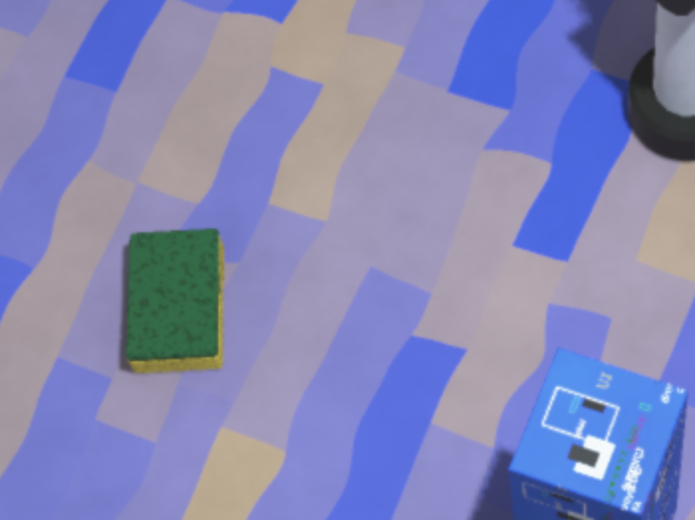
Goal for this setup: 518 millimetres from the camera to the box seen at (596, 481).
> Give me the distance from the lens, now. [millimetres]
Estimated at 1155 mm.
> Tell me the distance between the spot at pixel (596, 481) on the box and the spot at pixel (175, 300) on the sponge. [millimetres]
Around 366 mm, point to point.
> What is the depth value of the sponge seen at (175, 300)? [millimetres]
It's 1414 mm away.
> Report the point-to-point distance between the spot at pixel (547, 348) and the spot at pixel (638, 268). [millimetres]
Approximately 82 mm.
